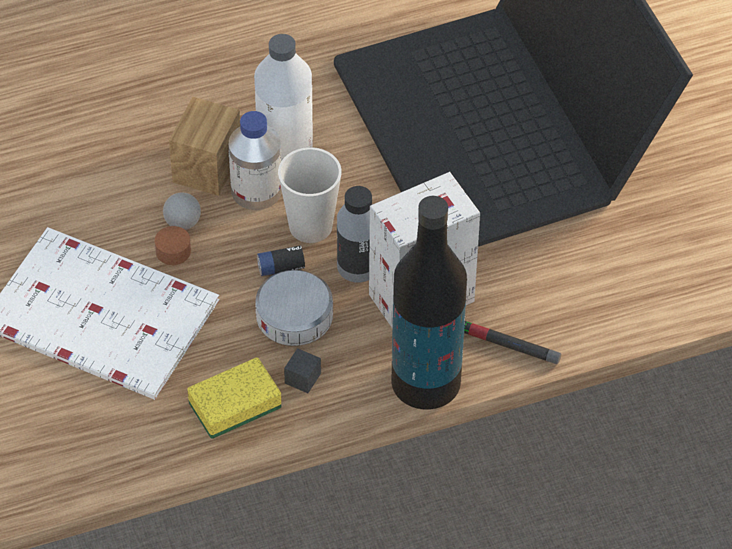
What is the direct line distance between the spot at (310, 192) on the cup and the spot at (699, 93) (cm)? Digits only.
50
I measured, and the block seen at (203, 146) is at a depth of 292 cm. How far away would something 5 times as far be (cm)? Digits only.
1460
